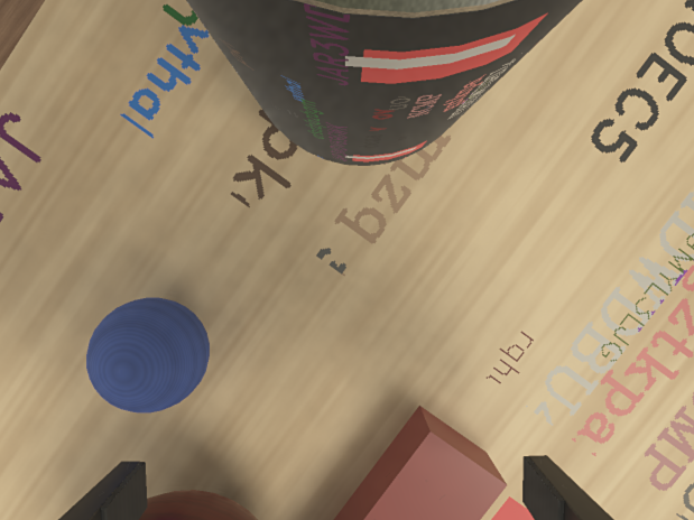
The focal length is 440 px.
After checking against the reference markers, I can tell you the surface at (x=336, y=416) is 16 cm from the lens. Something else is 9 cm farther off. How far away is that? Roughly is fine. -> 25 cm.
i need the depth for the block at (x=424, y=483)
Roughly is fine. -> 14 cm.
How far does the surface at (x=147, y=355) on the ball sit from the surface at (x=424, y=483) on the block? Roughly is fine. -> 9 cm.
